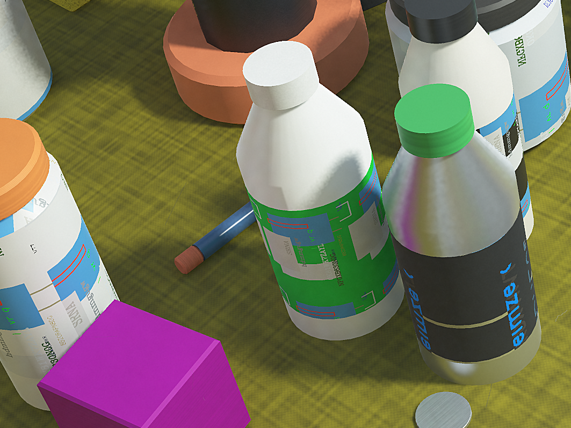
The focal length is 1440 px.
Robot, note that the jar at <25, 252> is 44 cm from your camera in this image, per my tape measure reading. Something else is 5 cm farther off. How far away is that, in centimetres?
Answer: 49 cm
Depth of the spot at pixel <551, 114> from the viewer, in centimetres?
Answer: About 52.6 cm
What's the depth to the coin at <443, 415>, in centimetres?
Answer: About 45.3 cm
